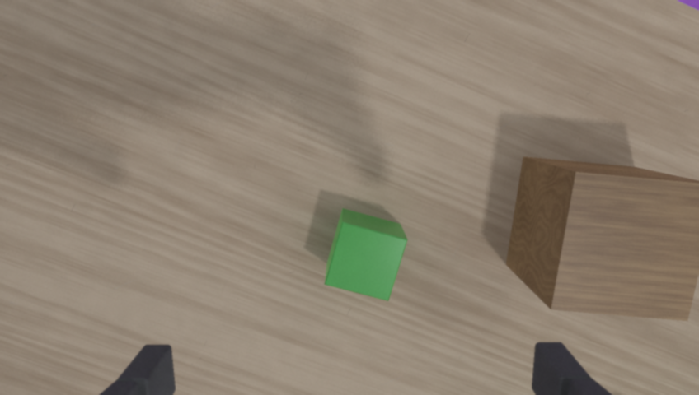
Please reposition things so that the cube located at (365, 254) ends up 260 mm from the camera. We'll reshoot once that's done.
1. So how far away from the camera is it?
Looks like 221 mm.
